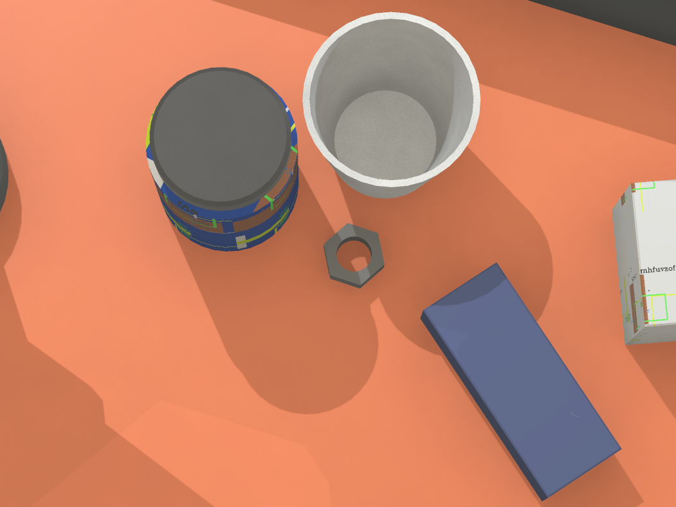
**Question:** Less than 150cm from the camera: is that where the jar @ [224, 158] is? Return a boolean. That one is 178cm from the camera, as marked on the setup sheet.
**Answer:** false

